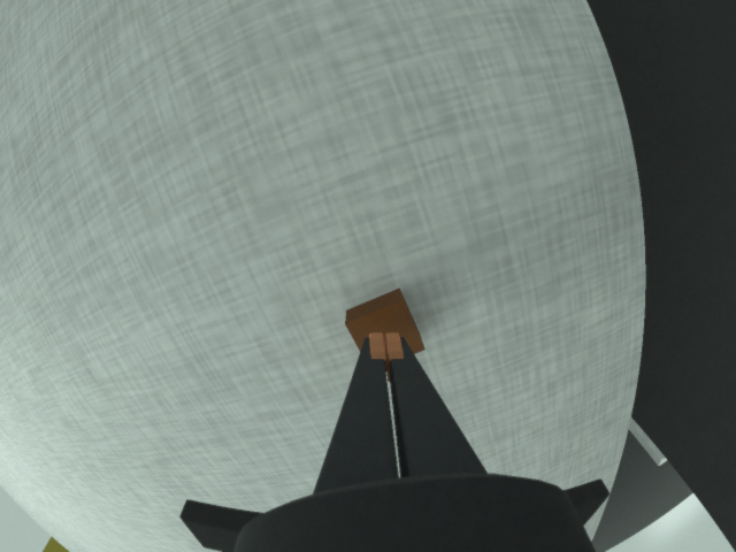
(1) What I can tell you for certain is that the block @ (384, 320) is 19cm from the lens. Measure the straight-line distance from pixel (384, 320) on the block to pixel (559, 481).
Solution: It comes to 31.1cm.
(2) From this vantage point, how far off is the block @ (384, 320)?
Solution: Using the given value, 19cm.
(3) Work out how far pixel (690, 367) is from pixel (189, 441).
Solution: I get 101.4cm.
